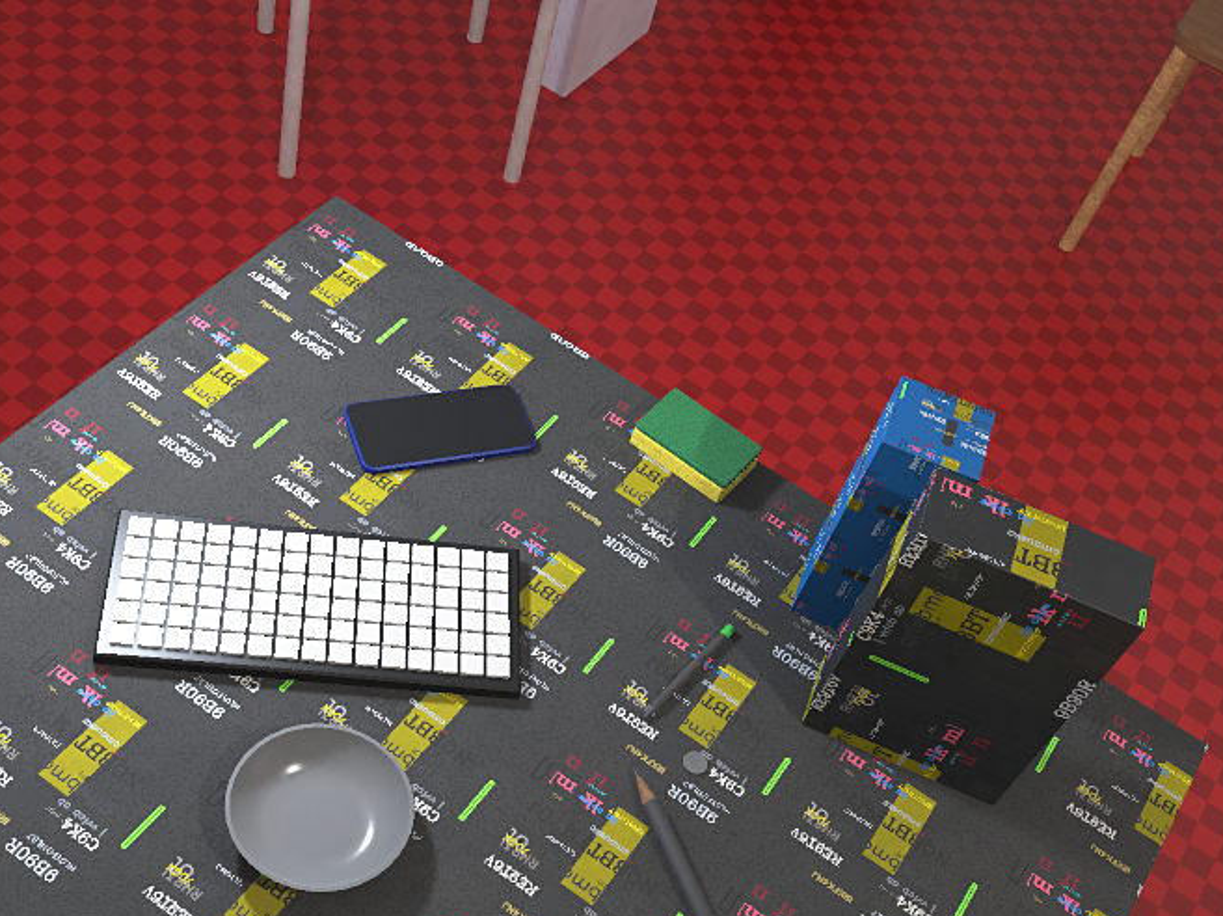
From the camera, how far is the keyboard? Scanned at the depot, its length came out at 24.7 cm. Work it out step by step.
Physical span = 24.7 cm, as given
Endpoints: (105, 586), (518, 621)
Span in the image = √((518 − 105)² + (621 − 586)²) = 414 px
Focal length ≈ 1620 px
Depth = focal length × physical span / span in the image = 1620 × 24.7 / 414 = 96.7 cm
